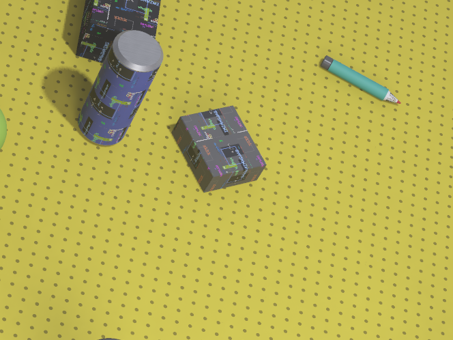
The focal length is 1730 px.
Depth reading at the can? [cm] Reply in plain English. The range from the camera to the can is 174 cm.
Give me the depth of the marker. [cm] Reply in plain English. The camera sees the marker at a depth of 196 cm.
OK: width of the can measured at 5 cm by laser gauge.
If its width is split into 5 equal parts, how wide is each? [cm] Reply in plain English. That comes to 1 cm.
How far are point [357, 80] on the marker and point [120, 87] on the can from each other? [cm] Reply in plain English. The segment joining point [357, 80] on the marker and point [120, 87] on the can has a length of 34 cm.
